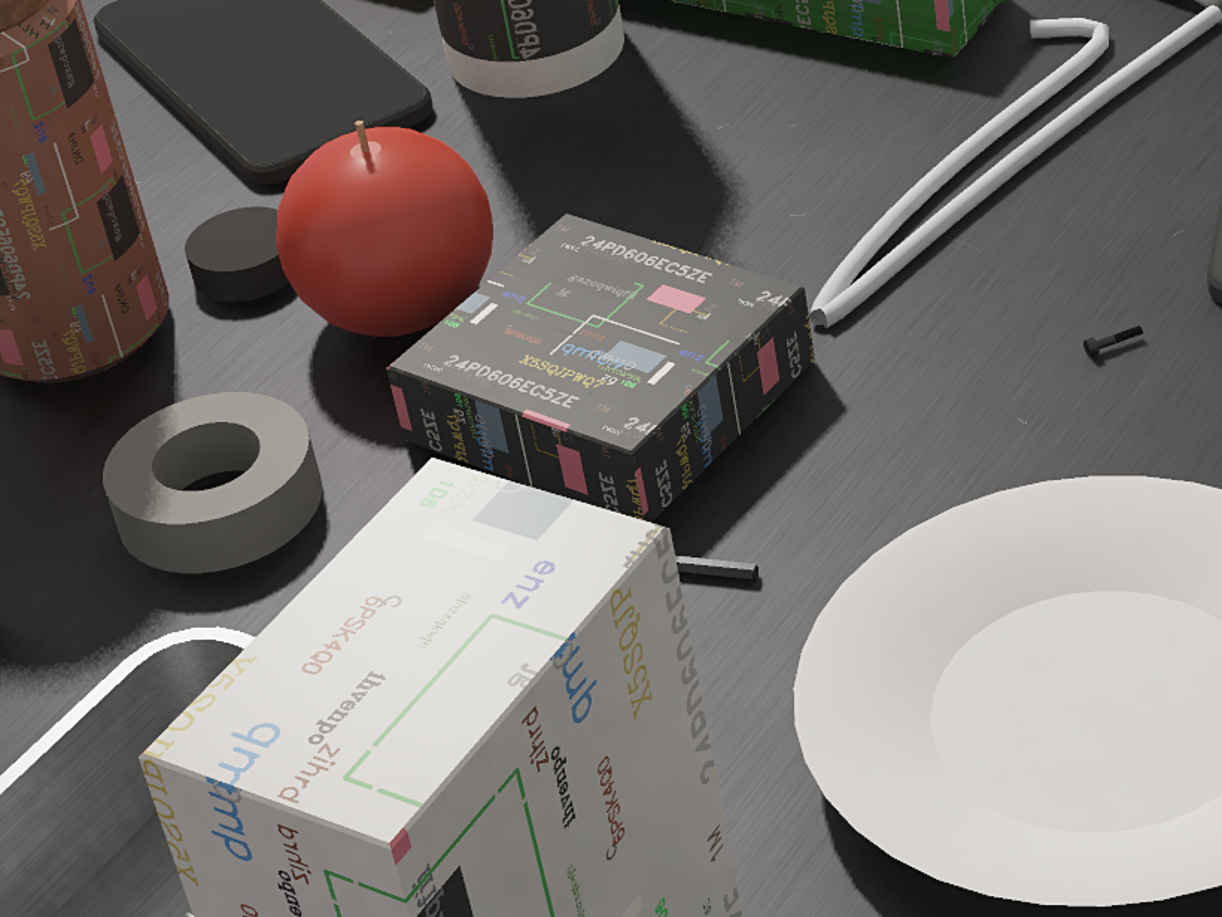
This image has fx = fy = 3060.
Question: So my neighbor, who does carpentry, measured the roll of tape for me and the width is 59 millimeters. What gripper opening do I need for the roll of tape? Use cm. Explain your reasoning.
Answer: Physical size = 5.9 cm (as stated)
So the width is 5.9 cm.
